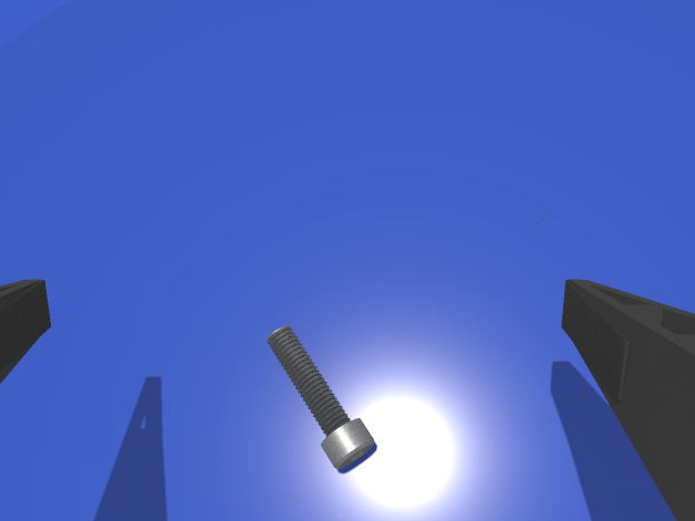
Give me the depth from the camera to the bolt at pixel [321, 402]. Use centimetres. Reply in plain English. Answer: The distance from the camera to the bolt at pixel [321, 402] is 17.6 centimetres.
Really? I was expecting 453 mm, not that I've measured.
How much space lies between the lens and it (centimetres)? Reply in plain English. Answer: The bolt at pixel [321, 402] is at a depth of 17.6 centimetres.
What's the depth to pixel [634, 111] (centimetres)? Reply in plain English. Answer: The range from the camera to pixel [634, 111] is 20.7 centimetres.
